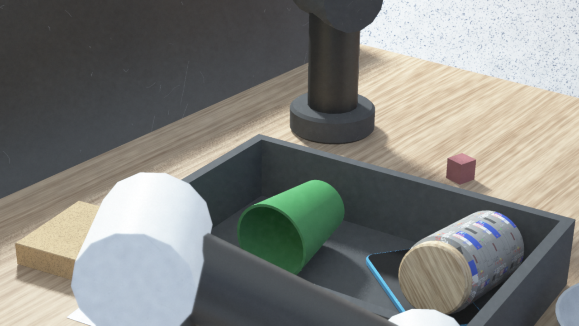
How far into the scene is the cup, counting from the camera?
115.5 cm
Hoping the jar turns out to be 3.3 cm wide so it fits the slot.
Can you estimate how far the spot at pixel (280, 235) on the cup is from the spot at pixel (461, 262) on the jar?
25 cm
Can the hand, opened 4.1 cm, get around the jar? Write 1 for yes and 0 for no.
0
